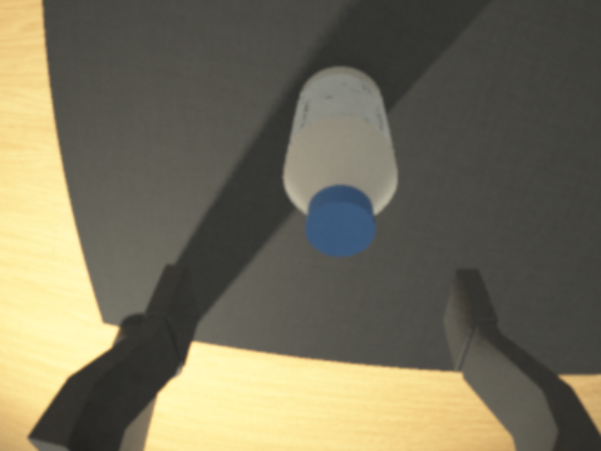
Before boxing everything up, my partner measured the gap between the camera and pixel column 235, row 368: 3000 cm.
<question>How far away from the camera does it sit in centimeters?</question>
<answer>I think there's been a mix-up: it looks like 184.6 cm, not 3000 cm.</answer>
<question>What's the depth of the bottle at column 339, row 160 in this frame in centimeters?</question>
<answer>Somewhere near 19.6 cm.</answer>
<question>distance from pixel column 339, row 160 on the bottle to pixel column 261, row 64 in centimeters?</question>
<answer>Just about 12.1 cm.</answer>
